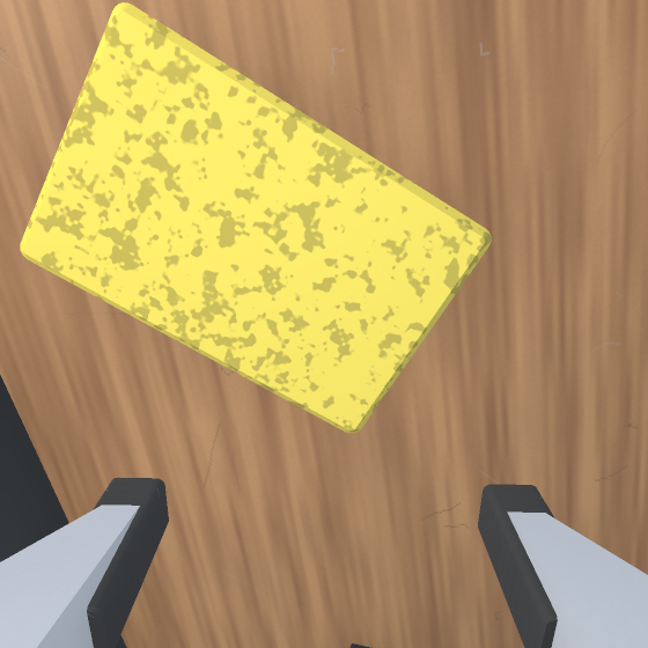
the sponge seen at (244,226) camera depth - 0.116 m.
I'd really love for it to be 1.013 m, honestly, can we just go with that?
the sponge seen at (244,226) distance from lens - 0.116 m.
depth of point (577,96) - 0.131 m.
